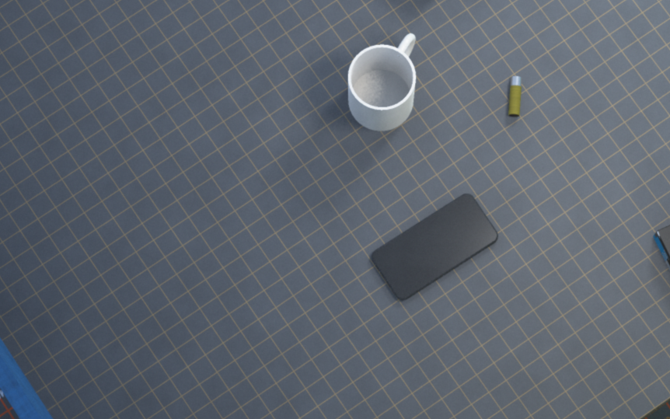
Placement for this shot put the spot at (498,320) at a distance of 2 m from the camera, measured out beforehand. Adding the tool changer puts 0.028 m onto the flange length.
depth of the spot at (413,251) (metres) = 2
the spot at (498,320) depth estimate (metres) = 2
